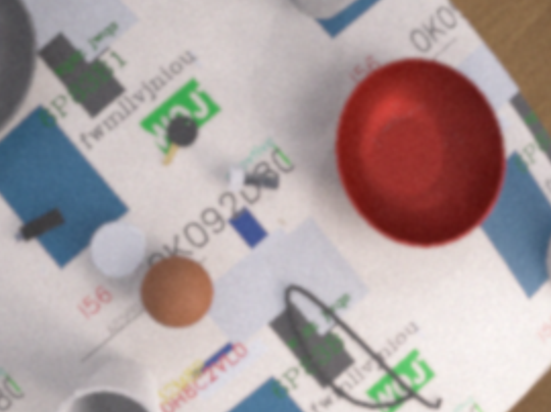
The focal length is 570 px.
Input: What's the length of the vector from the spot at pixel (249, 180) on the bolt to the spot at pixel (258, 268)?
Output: 73 millimetres.
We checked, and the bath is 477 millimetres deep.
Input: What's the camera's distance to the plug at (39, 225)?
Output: 433 millimetres.
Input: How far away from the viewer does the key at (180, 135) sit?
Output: 455 millimetres.
